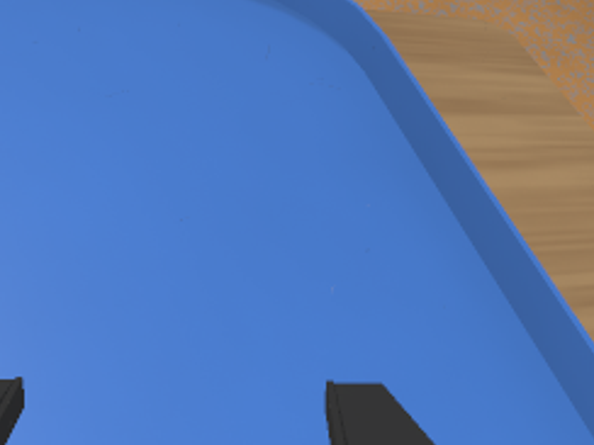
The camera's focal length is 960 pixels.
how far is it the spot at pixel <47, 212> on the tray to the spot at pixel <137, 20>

8.9 cm

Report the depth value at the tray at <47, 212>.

21.3 cm

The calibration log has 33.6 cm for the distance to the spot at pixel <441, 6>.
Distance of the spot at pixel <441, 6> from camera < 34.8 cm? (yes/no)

Yes

